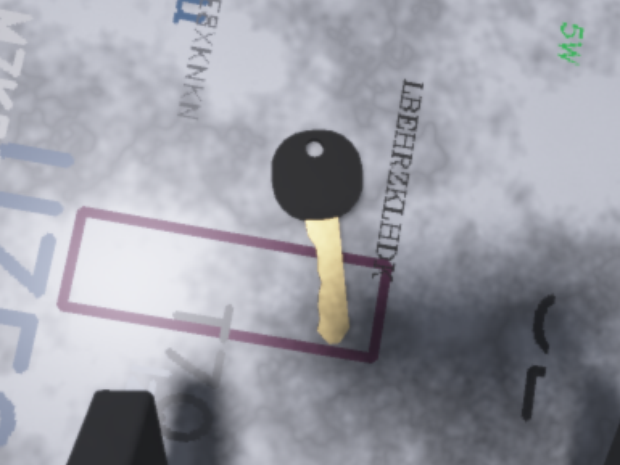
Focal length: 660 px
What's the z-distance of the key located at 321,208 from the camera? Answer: 144 mm
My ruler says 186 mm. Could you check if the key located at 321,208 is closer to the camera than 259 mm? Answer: yes
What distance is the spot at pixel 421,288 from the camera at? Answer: 189 mm
